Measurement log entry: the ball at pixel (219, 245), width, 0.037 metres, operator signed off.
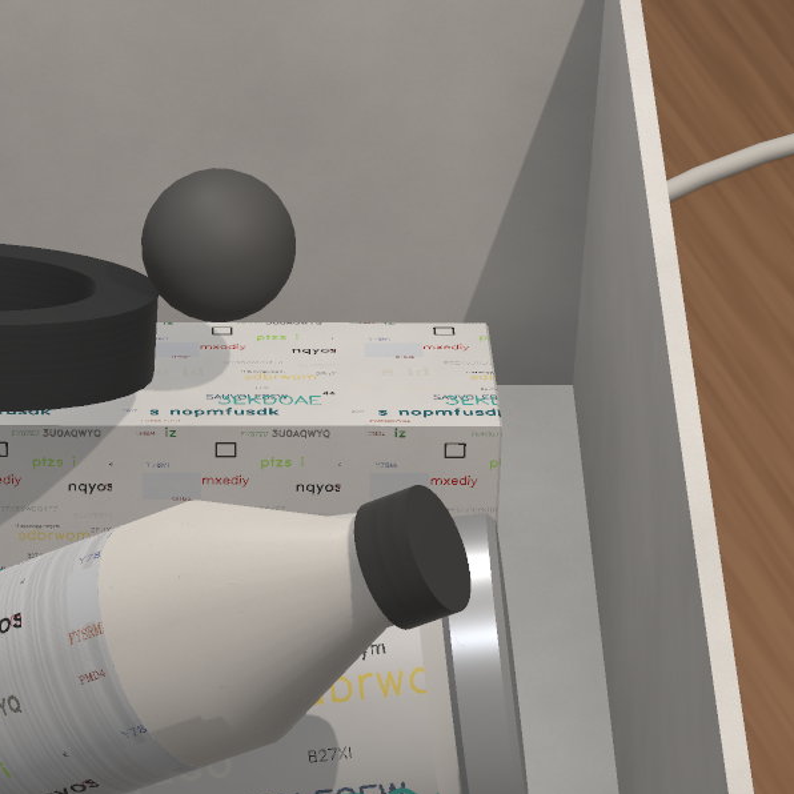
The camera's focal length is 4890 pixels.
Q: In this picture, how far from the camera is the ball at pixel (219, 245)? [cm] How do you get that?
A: Physical span ≈ 3.7 cm (given)
Edge pixels: (141, 245), (295, 245)
Span in the image = 295 − 141 = 154 px
Distance from the camera = focal length × physical span / span in the image = 4890 × 3.7 / 154 = 117.5 cm
